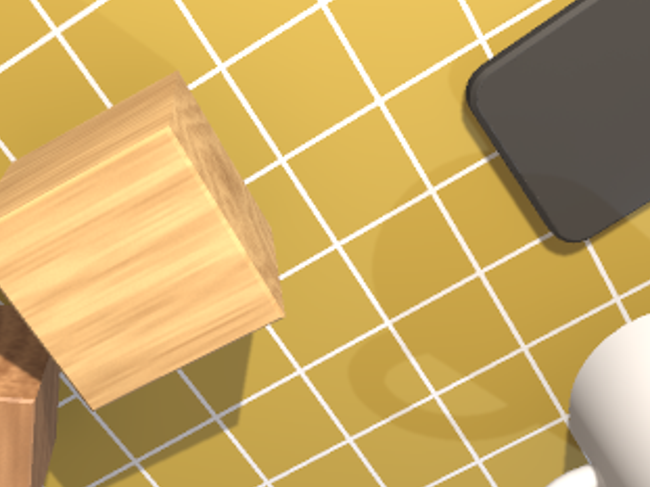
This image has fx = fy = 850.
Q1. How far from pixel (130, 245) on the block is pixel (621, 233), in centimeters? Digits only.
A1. 17.1

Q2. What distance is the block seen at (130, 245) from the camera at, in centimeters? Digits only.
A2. 21.2

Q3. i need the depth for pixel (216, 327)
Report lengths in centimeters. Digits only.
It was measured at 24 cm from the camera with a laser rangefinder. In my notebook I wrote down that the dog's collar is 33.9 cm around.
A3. 24

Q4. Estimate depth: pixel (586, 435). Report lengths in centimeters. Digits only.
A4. 33.3

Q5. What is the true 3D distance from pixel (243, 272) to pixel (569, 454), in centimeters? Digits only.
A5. 18.8

